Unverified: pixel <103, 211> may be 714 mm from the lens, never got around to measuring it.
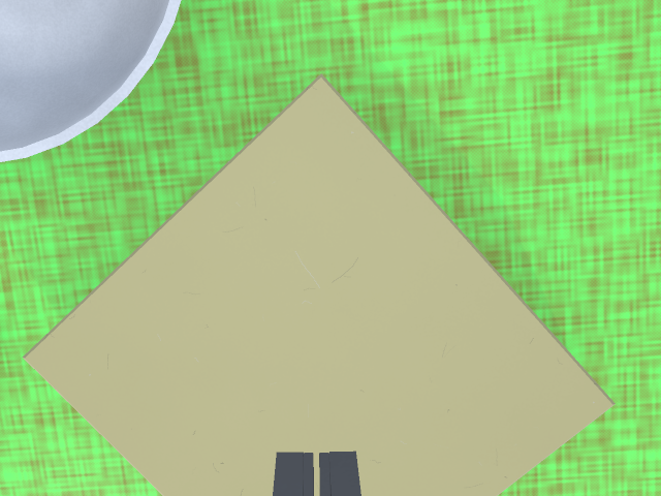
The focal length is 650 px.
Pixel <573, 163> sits 222 mm from the camera.
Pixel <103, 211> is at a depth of 226 mm.
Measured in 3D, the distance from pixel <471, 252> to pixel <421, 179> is 40 mm.
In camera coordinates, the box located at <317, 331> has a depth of 198 mm.
